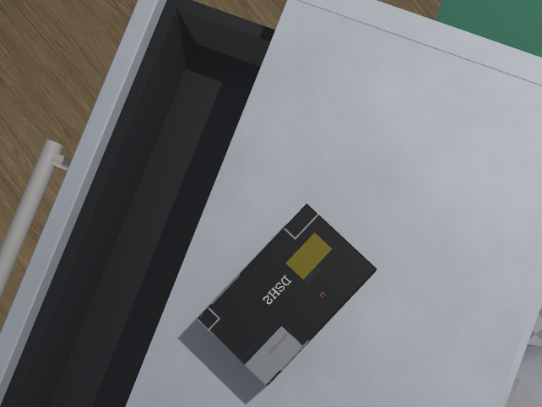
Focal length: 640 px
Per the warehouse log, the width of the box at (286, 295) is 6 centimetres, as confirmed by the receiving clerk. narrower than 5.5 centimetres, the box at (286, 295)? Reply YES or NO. NO
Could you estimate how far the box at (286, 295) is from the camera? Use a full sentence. Measured from the camera, the box at (286, 295) is 39.5 centimetres away.
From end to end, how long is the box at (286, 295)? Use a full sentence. Along its longest axis, the box at (286, 295) measures 9.8 centimetres.
